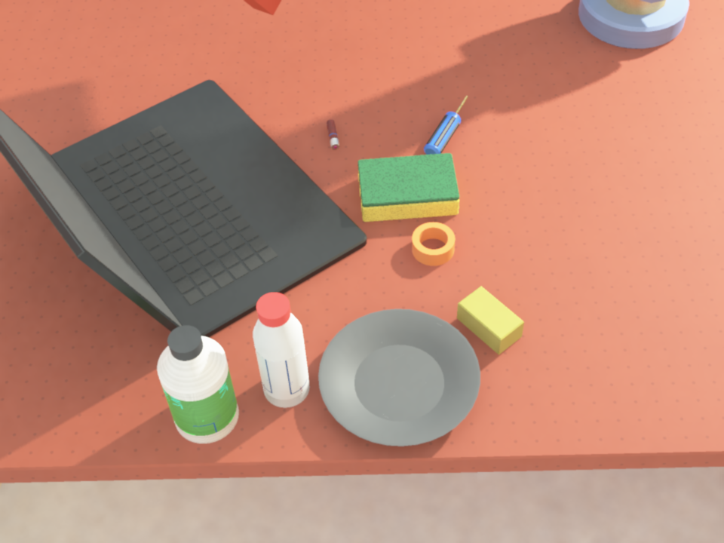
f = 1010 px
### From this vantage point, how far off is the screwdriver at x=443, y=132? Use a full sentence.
Relative to the camera, the screwdriver at x=443, y=132 sits at a depth of 1212 millimetres.

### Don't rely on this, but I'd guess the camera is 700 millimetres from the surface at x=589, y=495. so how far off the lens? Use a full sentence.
Measured from the camera, the surface at x=589, y=495 is 1600 millimetres away.

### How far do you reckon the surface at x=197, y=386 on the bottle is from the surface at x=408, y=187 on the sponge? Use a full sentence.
Taking depth into account, the surface at x=197, y=386 on the bottle and the surface at x=408, y=187 on the sponge are 367 millimetres apart.

